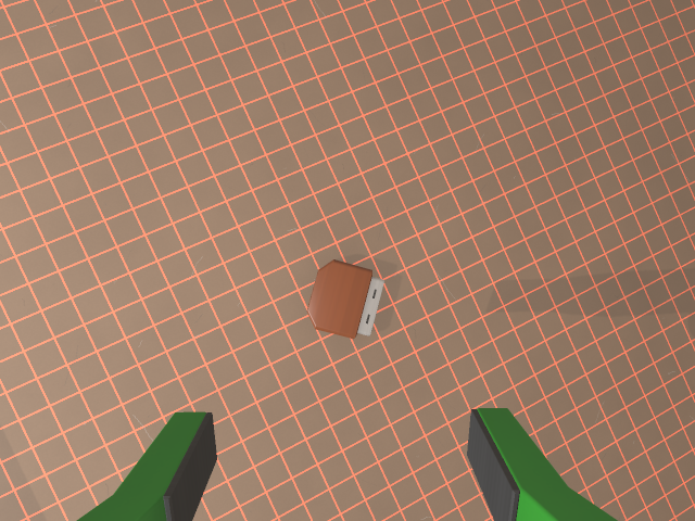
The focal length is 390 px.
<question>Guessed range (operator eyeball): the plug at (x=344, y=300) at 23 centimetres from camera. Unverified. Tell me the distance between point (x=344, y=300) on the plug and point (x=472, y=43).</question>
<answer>16.6 centimetres</answer>
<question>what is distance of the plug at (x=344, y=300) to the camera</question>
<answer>19.9 centimetres</answer>
